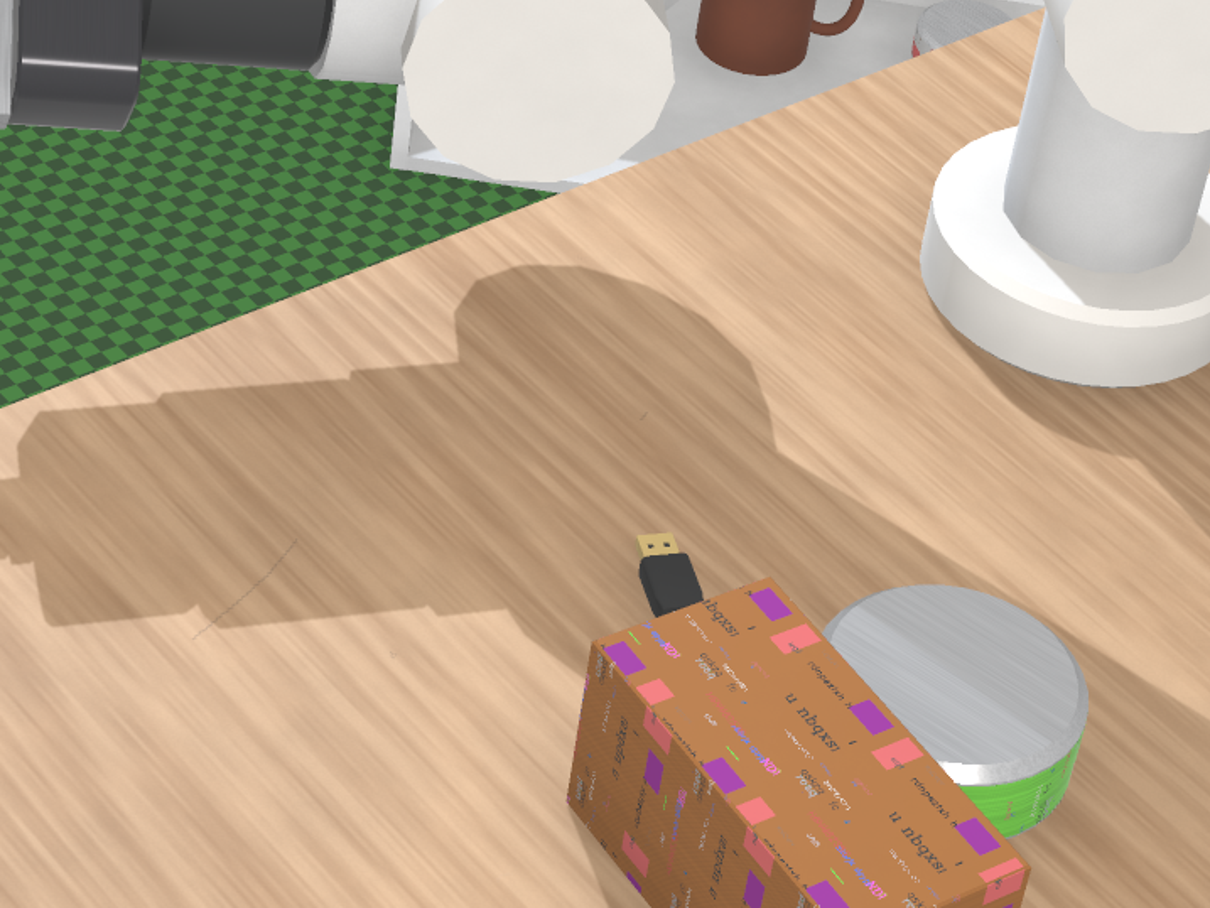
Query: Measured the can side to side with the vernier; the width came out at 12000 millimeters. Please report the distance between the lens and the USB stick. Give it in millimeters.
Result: Close to 1171 millimeters.
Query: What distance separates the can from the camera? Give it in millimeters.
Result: The can sits about 1114 millimeters away.
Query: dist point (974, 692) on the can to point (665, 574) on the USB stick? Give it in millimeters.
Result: My estimate is 116 millimeters.
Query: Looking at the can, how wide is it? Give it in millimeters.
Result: It looks closer to 82 millimeters, so I'd double-check that 12000 millimeters.
